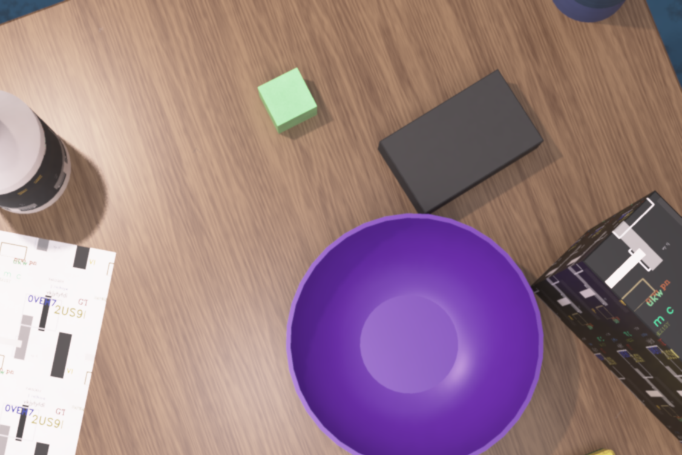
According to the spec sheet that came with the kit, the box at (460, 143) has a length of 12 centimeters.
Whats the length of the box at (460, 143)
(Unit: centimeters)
12 centimeters end to end.
